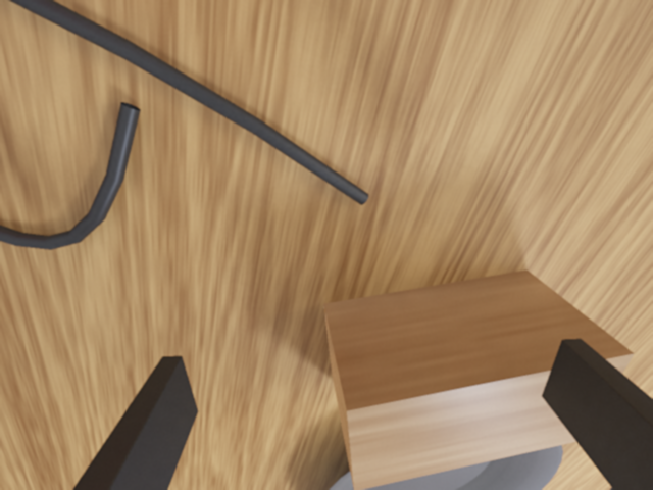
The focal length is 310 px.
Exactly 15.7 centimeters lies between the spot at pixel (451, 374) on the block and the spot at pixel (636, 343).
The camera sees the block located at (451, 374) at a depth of 9.2 centimeters.
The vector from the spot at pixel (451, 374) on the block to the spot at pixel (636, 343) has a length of 15.7 centimeters.
